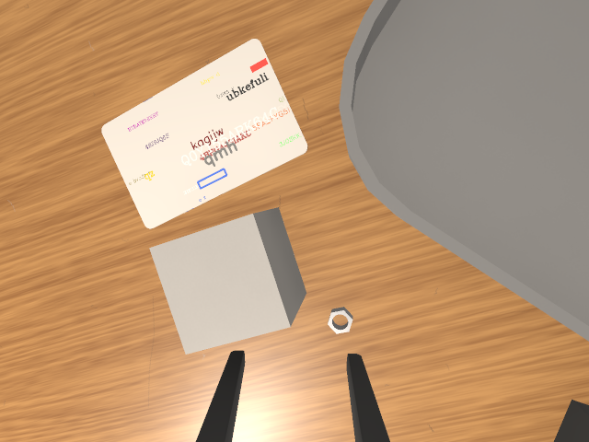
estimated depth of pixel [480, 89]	140 mm.
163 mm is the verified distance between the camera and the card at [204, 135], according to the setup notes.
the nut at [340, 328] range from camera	158 mm.
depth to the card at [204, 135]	163 mm.
